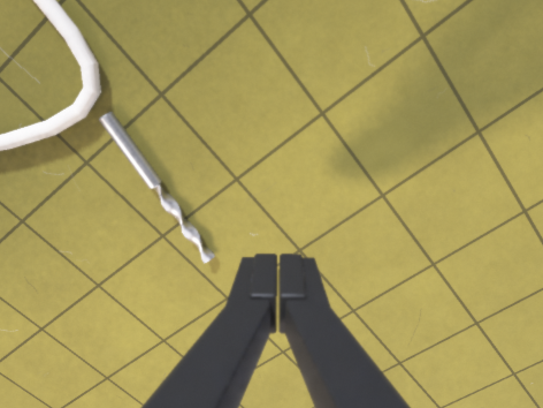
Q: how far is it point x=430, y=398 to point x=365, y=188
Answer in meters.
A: 0.131 m.
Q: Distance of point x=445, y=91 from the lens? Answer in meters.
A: 0.138 m.
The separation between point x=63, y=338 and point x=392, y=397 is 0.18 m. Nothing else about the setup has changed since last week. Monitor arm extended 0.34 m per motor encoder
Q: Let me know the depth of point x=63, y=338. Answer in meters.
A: 0.193 m.
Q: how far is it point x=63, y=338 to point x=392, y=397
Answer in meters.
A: 0.18 m.
